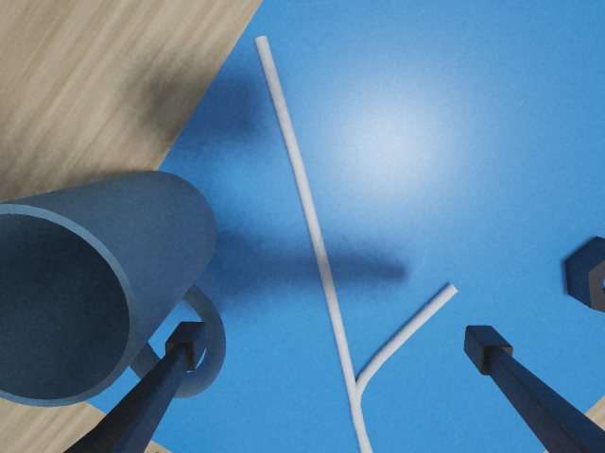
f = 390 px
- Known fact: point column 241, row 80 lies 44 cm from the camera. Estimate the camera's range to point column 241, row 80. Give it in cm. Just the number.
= 44
